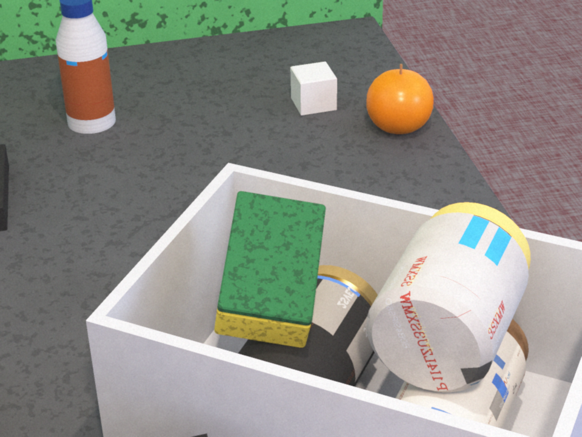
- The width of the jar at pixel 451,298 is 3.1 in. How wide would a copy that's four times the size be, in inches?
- 12.4 in
